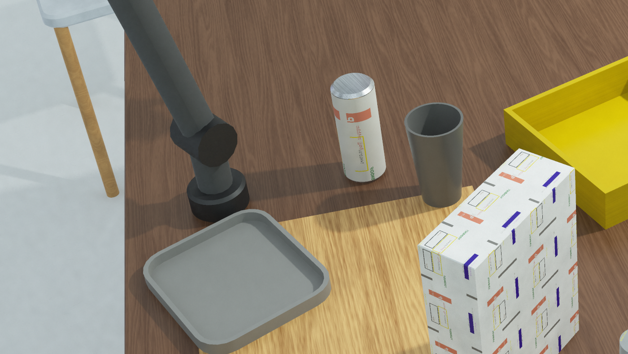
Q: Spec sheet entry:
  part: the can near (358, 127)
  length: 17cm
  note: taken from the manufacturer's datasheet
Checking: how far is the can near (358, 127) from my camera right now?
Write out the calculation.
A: Actual size = 17.0 cm (as stated)
Edge pixels: (350, 73), (366, 182)
Apparent size = √((366 − 350)² + (182 − 73)²) = 110 px
Focal length ≈ 1250 px
Depth = focal length × actual size / apparent size = 1250 × 17.0 / 110 = 193.2 cm
